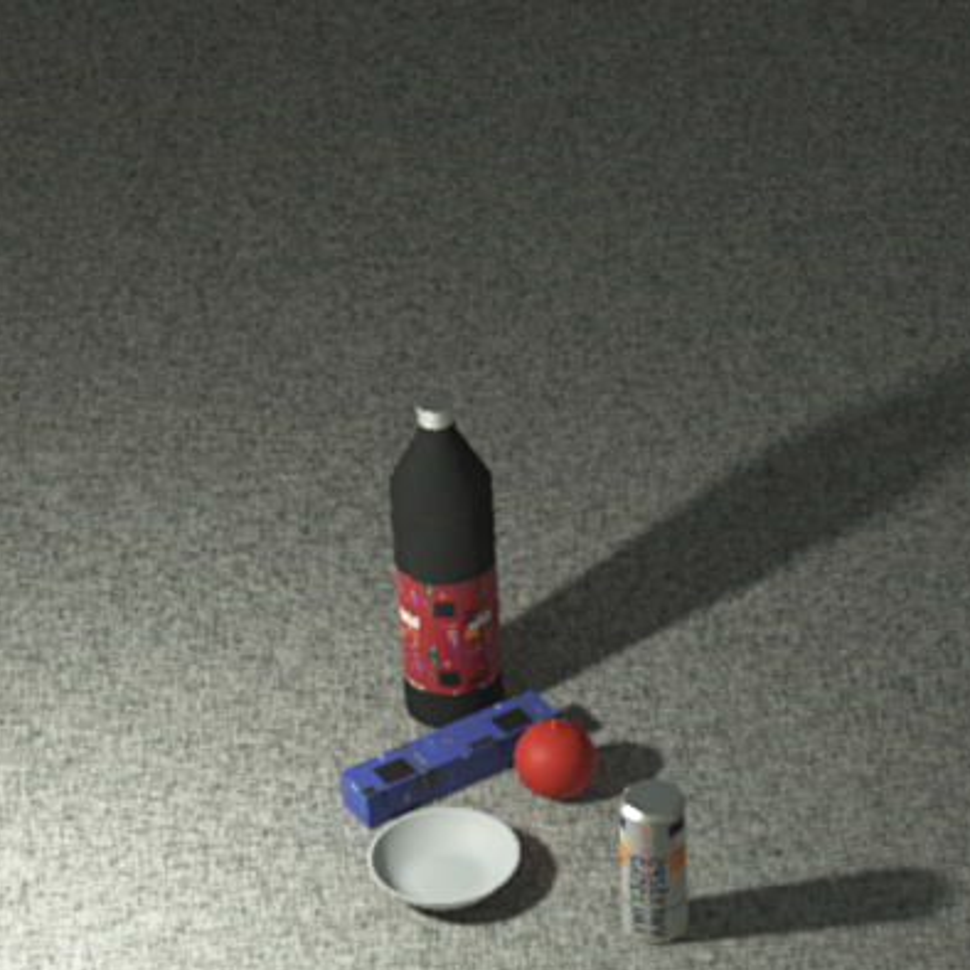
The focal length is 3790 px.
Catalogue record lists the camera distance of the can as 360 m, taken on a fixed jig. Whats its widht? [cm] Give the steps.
360 m can't be right, so I'll go by the picture.
Depth ≈ 302.7 cm
Opposite edges: (621, 862), (685, 860)
Apparent size = √((685 − 621)² + (862 − 860)²) = 64 px
Physical size = depth × apparent size / focal length = 302.7 × 64 / 3790 = 5.1 cm
